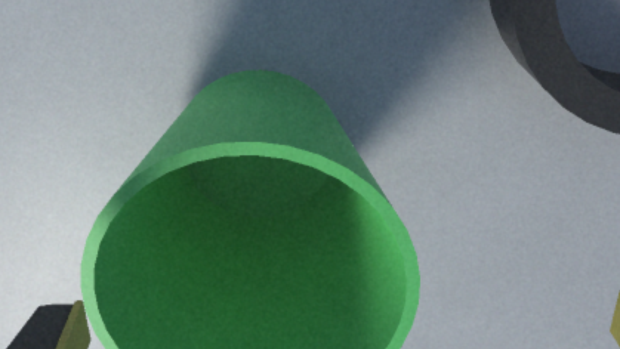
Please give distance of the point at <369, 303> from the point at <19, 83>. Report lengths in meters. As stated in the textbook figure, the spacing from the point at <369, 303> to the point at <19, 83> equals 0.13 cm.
Roughly 0.127 m. The 0.13 cm figure must have the wrong number or unit.
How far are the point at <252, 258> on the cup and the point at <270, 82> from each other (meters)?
0.056 m
